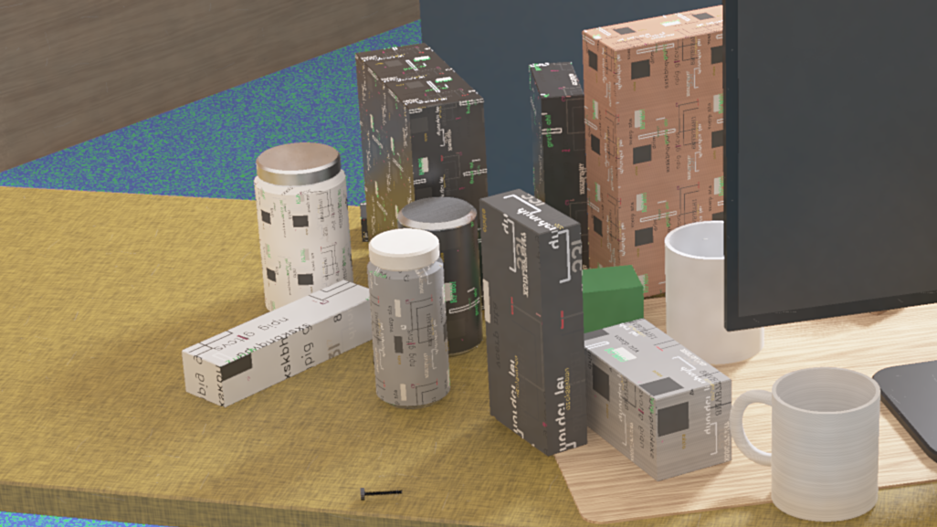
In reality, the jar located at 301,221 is 0.08 m wide.
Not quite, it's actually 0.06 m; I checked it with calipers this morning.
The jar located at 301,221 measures 0.06 m across.
